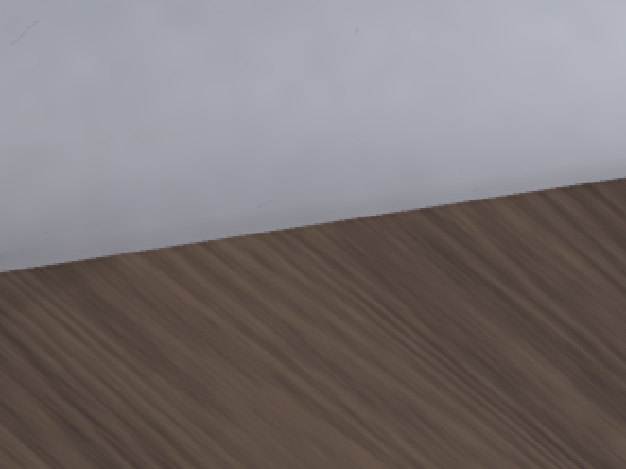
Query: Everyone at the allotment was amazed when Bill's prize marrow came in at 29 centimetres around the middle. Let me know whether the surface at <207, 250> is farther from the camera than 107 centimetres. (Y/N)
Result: Y.
